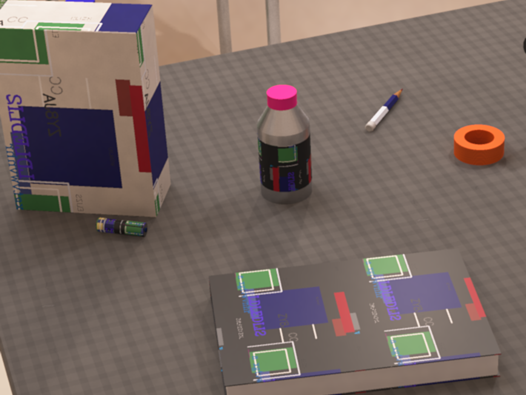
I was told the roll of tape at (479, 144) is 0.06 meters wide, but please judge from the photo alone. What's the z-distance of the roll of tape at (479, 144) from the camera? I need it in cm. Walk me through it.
Physical size ≈ 5.2 cm
Edges: (454, 145), (503, 145)
Size in the image = 503 − 454 = 49 px
Focal length ≈ 1440 px
Distance = focal length × physical size / size in the image = 1440 × 5.2 / 49 = 152.8 cm
